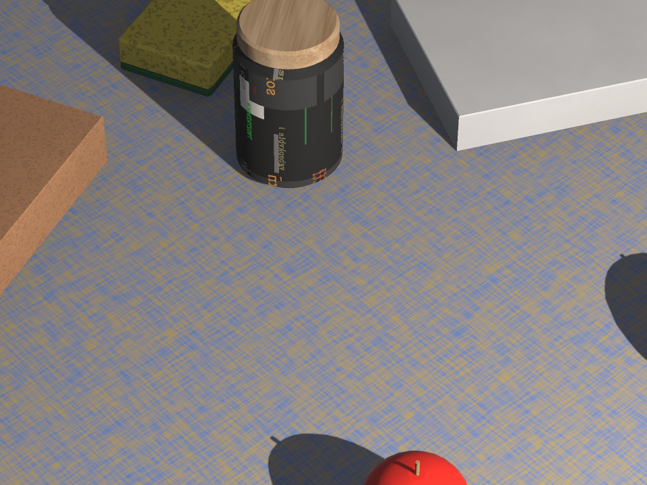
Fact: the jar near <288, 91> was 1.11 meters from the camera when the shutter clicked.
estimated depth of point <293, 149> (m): 1.14
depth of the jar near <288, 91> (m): 1.11
